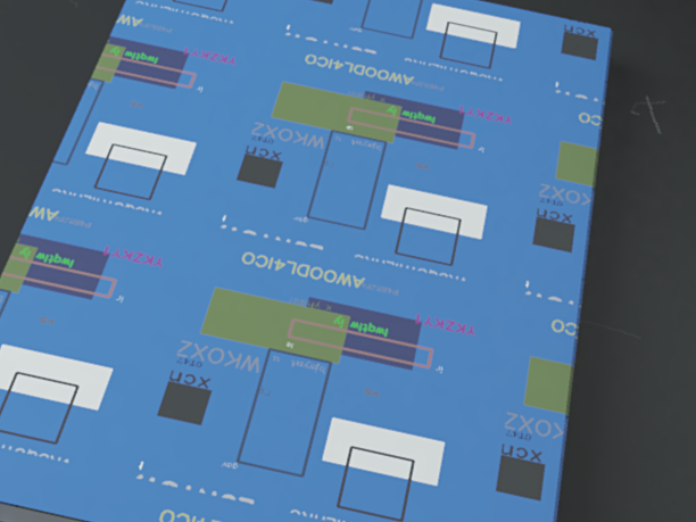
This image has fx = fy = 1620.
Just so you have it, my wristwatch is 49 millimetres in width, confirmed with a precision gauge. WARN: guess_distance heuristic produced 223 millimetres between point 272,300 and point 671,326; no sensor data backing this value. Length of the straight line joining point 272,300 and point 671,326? Around 124 millimetres
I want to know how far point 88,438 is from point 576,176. Around 181 millimetres
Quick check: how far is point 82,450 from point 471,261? Around 132 millimetres
